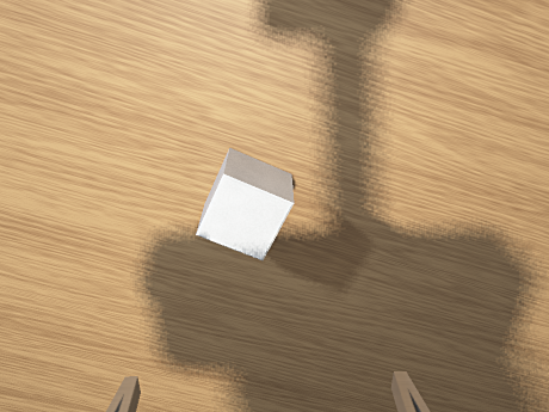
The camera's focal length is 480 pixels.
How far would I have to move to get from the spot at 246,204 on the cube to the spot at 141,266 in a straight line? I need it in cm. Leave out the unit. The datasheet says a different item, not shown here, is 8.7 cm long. 8.6
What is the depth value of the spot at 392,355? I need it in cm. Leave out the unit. 28.1
